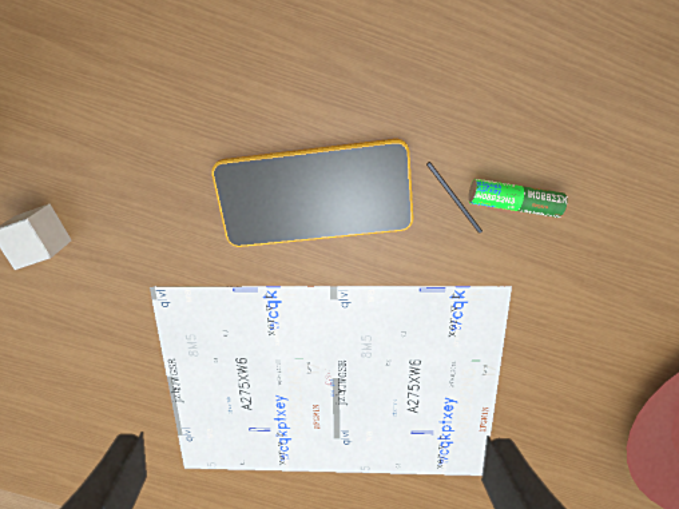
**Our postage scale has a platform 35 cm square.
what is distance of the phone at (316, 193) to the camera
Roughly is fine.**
Estimated at 38 cm.

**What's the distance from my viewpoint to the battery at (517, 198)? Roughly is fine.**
Somewhere near 37 cm.

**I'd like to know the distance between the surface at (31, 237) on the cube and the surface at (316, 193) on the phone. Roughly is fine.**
The distance is about 21 cm.

